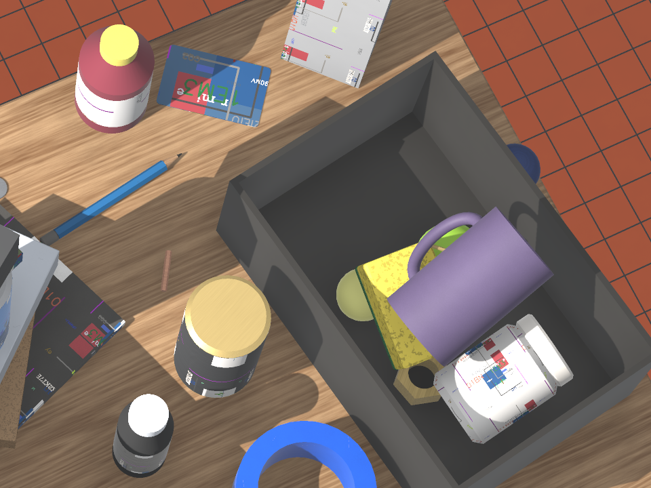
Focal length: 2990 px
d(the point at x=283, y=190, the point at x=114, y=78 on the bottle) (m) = 0.18
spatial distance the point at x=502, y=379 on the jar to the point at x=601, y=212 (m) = 1.1
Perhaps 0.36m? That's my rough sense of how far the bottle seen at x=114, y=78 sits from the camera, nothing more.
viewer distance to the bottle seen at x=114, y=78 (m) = 2.35
